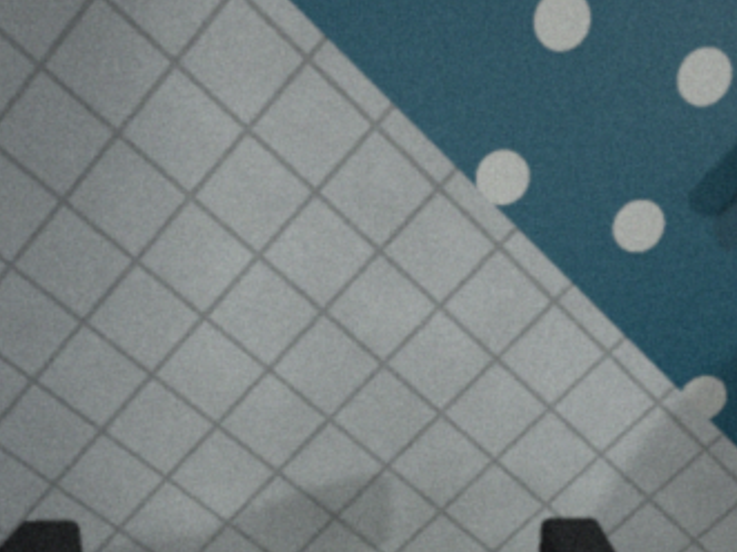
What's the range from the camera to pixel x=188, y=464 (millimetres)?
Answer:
135 millimetres.
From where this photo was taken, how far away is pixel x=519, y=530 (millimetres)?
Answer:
140 millimetres.
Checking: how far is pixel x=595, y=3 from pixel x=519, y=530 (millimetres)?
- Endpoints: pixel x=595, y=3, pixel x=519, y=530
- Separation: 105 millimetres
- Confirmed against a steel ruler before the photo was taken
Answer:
105 millimetres.
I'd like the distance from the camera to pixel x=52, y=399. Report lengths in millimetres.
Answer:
131 millimetres.
